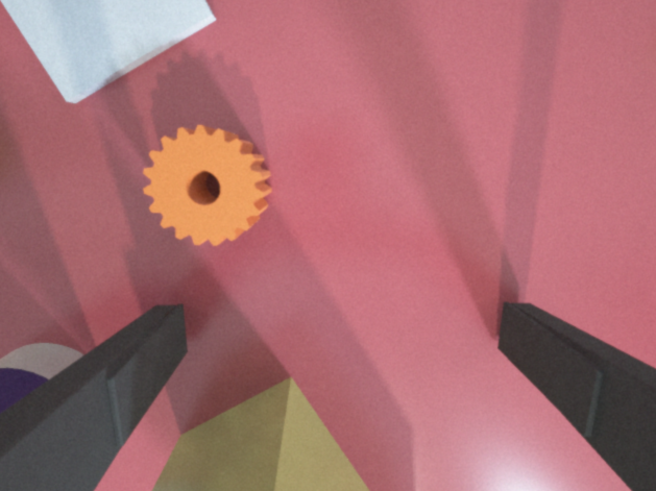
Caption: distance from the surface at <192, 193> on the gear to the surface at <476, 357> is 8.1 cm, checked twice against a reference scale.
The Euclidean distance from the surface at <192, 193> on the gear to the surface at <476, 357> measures 8.1 cm.
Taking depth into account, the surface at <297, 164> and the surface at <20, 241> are 6.9 cm apart.
